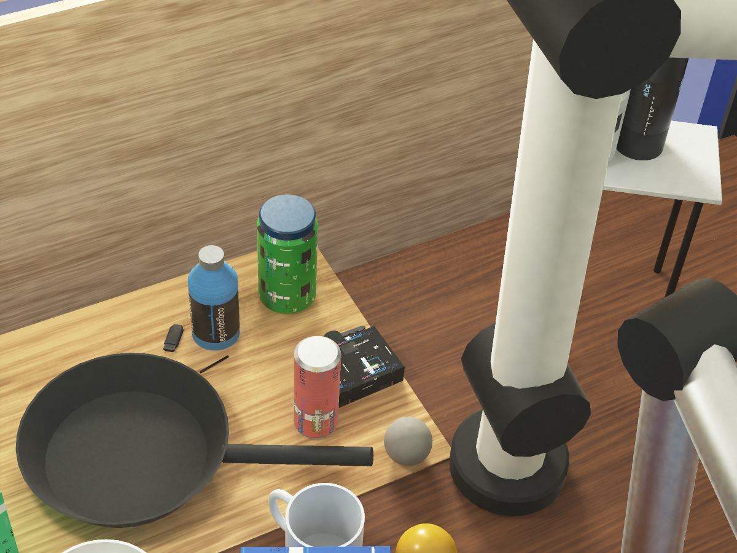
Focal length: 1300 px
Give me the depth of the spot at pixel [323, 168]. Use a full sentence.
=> The z-distance from the camera to the spot at pixel [323, 168] is 203.1 centimeters.
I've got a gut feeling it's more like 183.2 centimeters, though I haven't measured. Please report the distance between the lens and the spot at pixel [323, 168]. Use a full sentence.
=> The camera sees the spot at pixel [323, 168] at a depth of 203.1 centimeters.
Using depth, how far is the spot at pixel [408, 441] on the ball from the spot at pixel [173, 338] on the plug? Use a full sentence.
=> A straight line from the spot at pixel [408, 441] on the ball to the spot at pixel [173, 338] on the plug would be 34.3 centimeters long.
